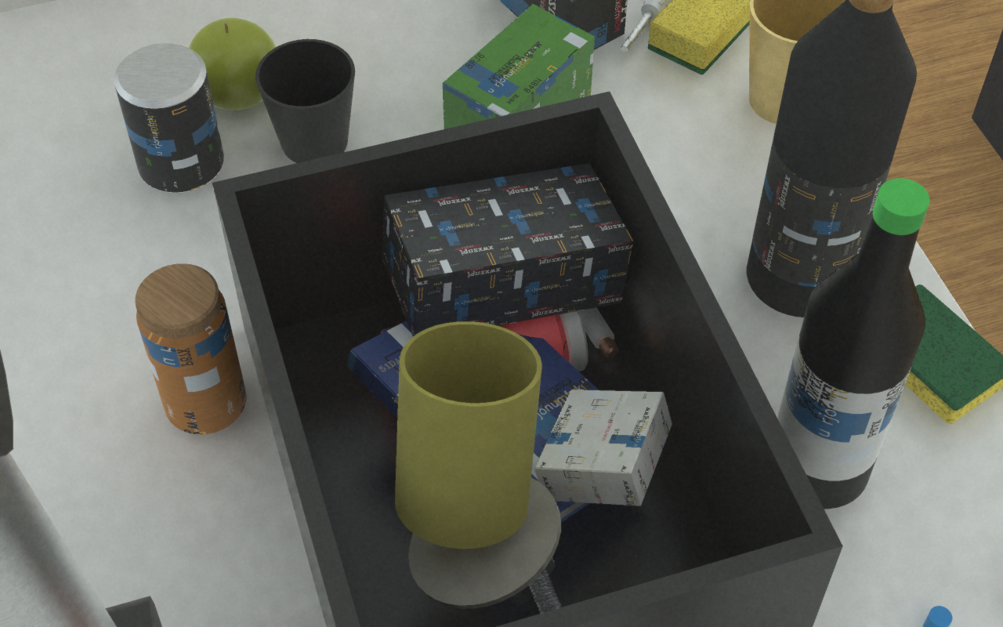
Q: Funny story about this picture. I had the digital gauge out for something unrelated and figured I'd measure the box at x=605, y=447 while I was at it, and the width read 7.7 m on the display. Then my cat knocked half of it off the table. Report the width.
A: That 7.7 m doesn't fit this picture. I'd estimate 7.7 centimetres.
